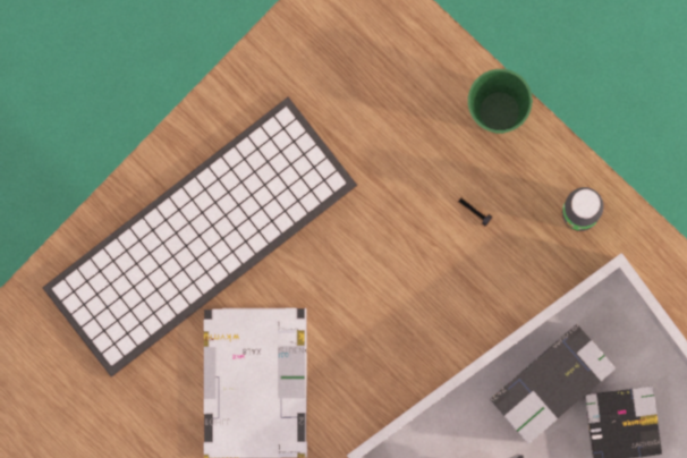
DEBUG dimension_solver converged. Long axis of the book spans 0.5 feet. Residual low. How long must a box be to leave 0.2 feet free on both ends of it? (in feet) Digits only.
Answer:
0.9
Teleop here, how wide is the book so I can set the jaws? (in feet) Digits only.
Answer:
0.3
